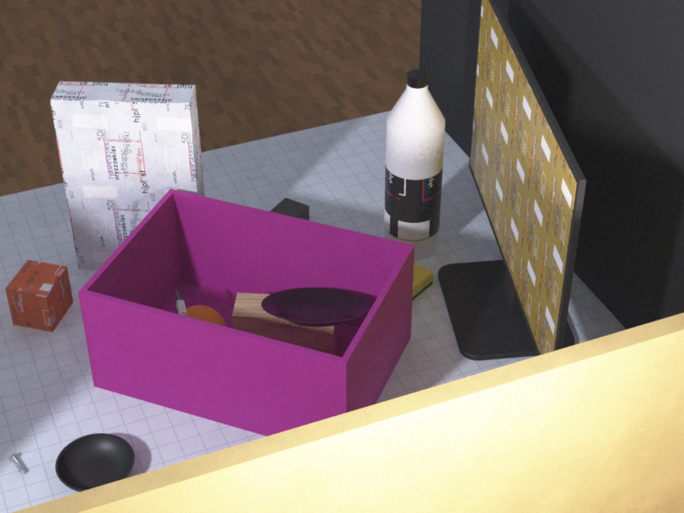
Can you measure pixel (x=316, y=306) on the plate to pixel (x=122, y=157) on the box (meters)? 0.36 m
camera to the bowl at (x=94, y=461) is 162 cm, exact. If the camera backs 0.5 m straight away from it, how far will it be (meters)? 2.12 m
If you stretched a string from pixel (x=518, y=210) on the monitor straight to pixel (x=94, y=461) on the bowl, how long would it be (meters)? 0.66 m
